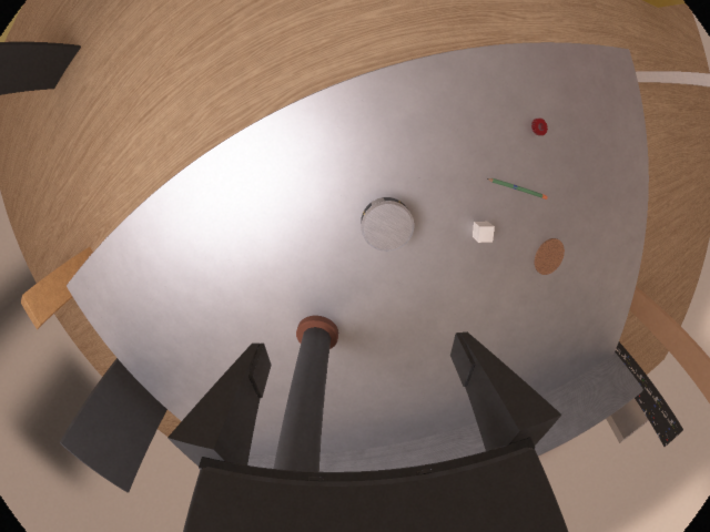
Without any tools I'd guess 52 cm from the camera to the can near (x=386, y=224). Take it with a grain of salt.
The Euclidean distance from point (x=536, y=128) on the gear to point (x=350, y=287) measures 46 cm.
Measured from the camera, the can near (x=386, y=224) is 40 cm away.
